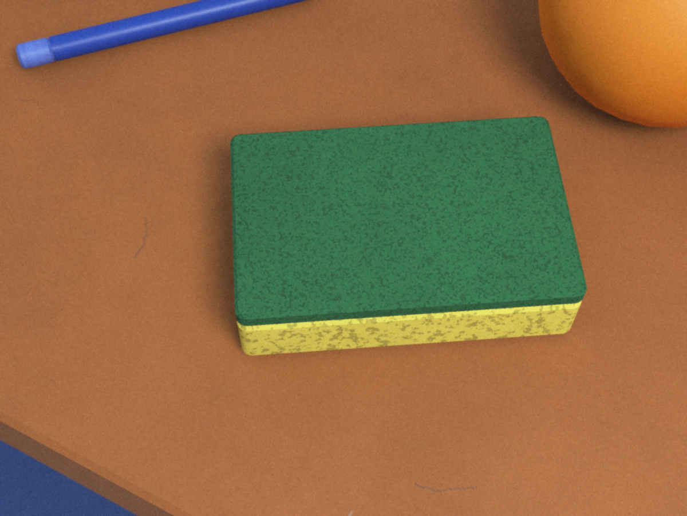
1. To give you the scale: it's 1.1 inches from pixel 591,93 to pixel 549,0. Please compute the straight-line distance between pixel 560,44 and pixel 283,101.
3.3 inches
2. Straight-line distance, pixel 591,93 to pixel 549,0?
I get 1.1 inches.
